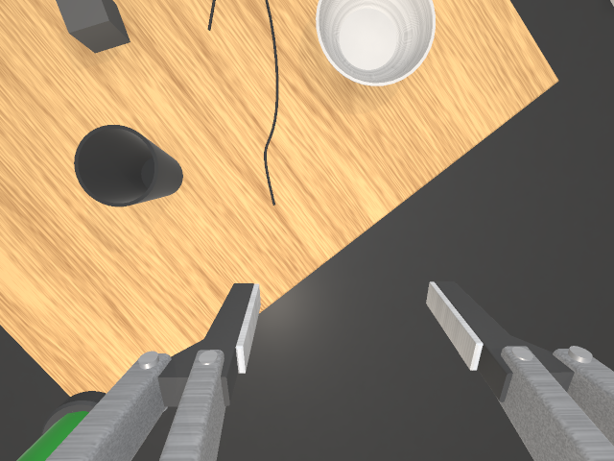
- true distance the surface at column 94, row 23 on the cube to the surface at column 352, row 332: 1.231 meters
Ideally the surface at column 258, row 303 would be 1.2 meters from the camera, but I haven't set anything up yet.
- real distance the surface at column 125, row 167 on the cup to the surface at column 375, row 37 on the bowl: 0.298 meters
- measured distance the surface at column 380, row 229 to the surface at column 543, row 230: 0.703 meters
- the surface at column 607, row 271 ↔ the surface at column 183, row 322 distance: 1.747 meters
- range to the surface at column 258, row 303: 0.114 meters
